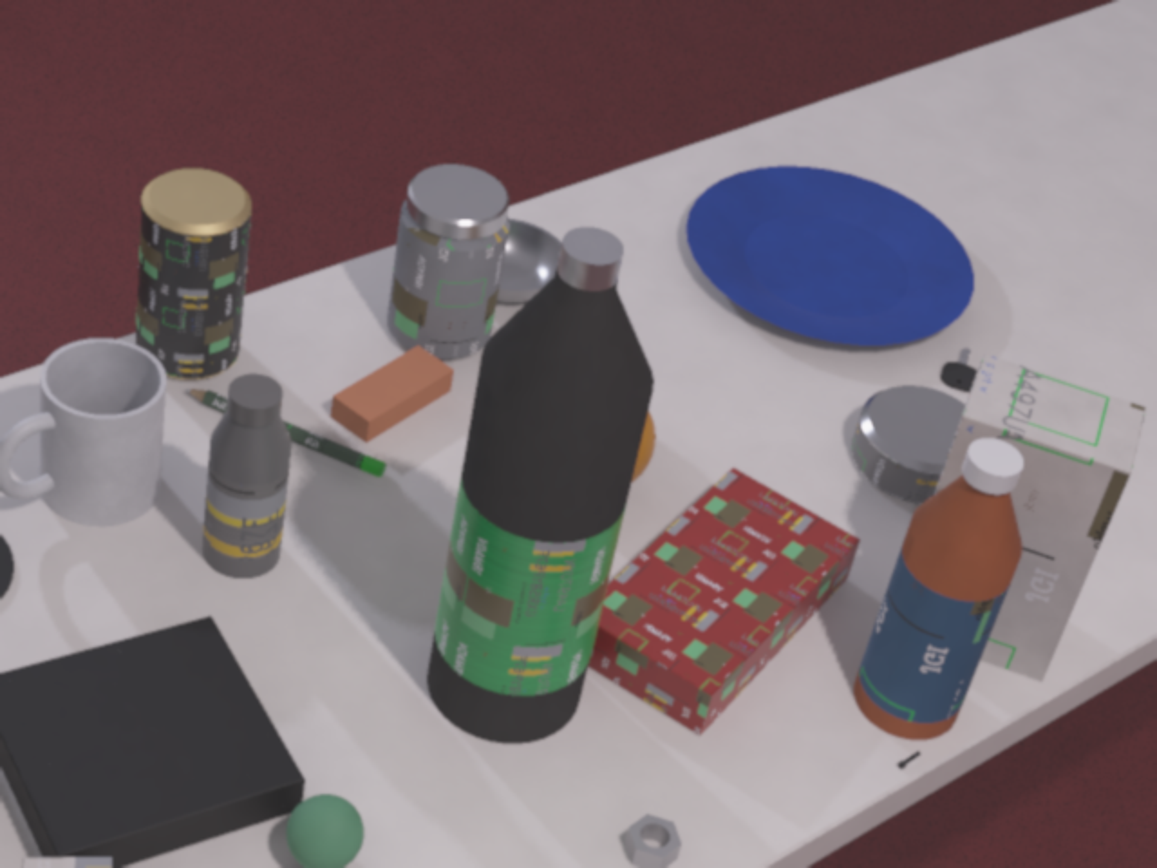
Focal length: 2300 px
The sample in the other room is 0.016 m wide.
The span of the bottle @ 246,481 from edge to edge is 0.04 m.
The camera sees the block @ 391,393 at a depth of 1.45 m.
